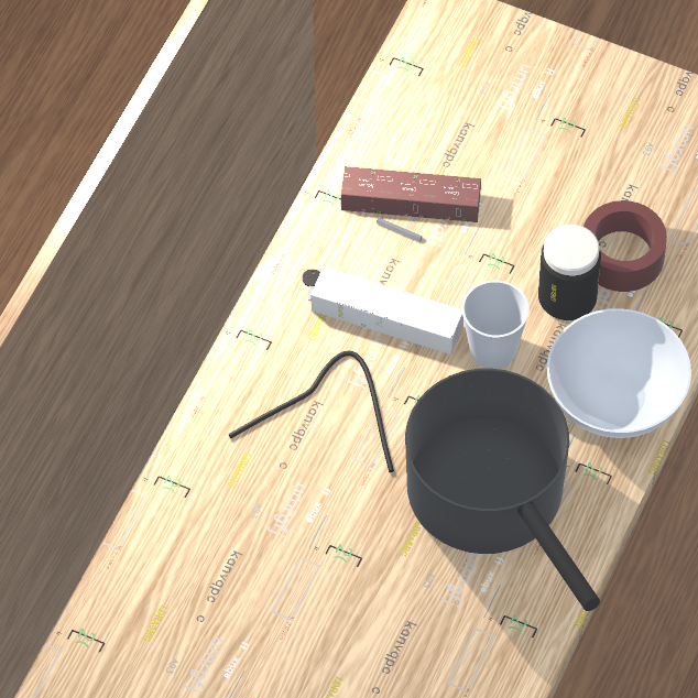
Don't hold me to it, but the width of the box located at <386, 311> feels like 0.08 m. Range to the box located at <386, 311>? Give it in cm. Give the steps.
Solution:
Physical size ≈ 5.6 cm
Edge pixels: (380, 331), (393, 289)
Apparent size = √((393 - 380)² + (331 - 289)²) = 44 px
Focal length ≈ 3730 px
Depth = focal length · physical size / apparent size = 3730 · 5.6 / 44 = 474.7 cm
